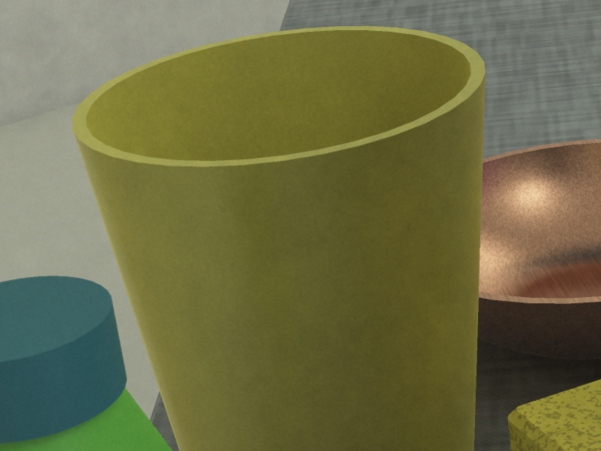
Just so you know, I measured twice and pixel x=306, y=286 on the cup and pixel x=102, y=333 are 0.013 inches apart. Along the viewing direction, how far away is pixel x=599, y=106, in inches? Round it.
Looks like 27 inches.

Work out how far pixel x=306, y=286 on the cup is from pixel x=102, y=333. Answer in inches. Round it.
About 4 inches, going by the photo. Is 0.013 inches a typo?

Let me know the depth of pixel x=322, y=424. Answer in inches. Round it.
I'd say 15 inches.

